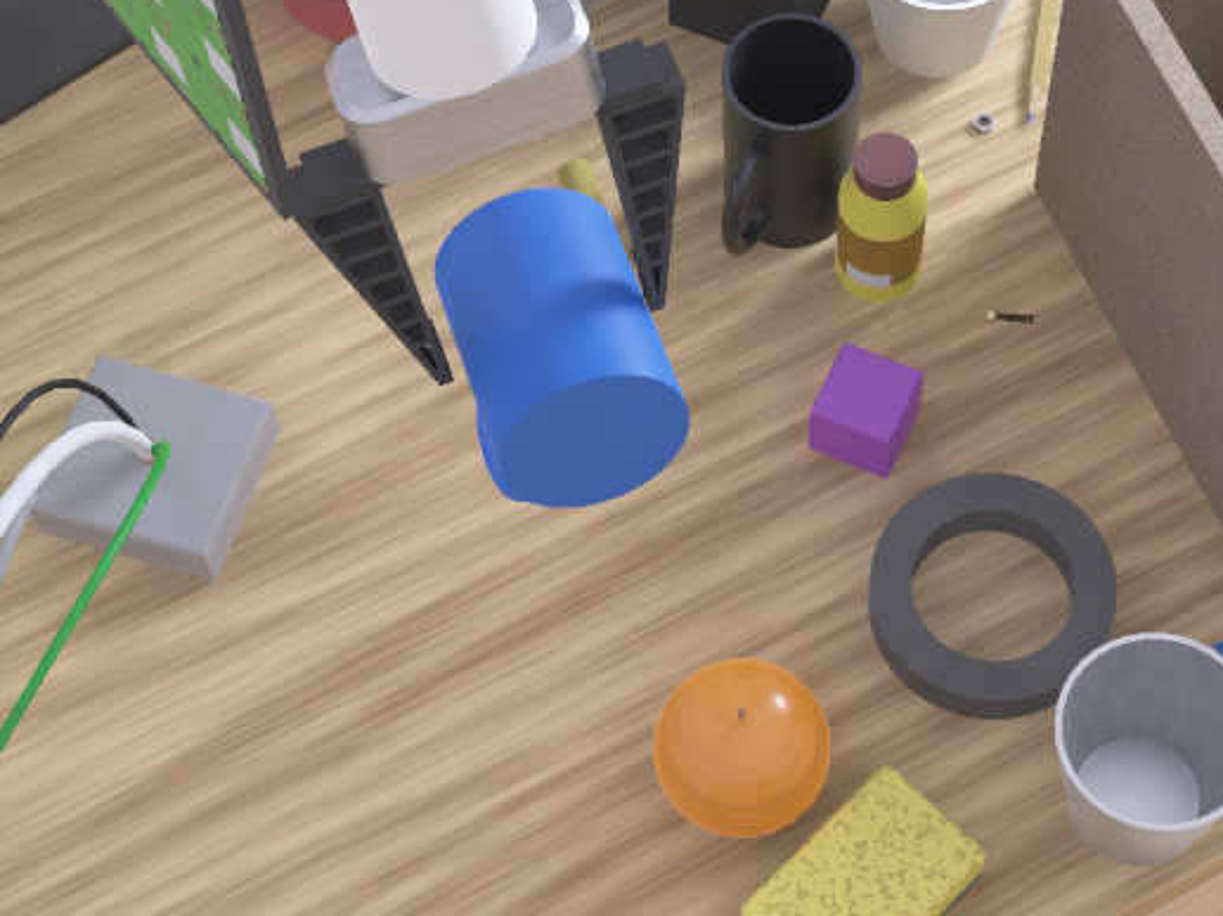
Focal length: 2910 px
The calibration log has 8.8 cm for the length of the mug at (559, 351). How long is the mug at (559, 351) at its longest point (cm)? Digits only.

8.8

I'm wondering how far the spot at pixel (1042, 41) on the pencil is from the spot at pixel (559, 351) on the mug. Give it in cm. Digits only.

36.9

